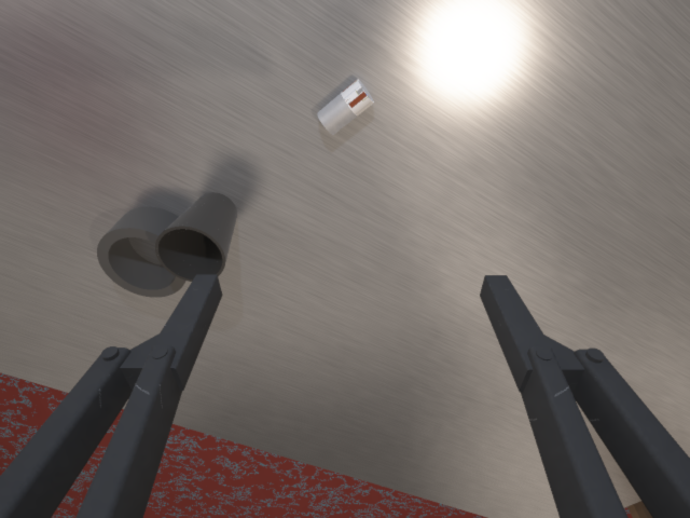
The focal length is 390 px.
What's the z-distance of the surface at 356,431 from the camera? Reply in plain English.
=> Its depth is about 73.3 centimetres.
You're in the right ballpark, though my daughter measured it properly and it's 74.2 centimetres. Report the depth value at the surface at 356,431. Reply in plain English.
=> That's 74.2 centimetres.
